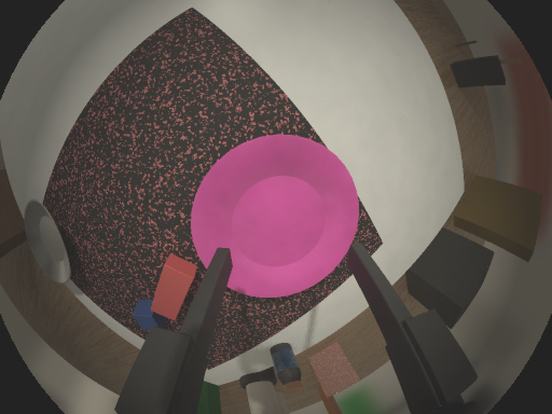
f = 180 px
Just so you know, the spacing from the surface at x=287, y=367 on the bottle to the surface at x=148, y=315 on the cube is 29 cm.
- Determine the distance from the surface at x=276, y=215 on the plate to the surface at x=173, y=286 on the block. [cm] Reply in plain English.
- Straight line: 18.1 cm.
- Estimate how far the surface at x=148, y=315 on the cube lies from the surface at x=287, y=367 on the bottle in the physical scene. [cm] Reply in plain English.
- From what you told me, 29 cm.
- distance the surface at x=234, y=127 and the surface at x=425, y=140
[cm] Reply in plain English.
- It comes to 39.4 cm.
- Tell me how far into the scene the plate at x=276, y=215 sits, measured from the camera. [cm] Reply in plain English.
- It's 25.1 cm away.
